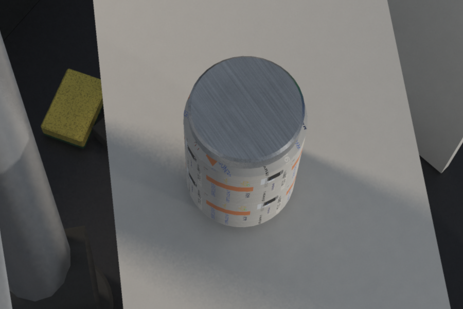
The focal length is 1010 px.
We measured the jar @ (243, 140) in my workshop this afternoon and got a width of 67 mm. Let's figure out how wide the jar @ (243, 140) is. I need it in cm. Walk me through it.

Real span = 6.7 cm (given)
Answer: 6.7 cm
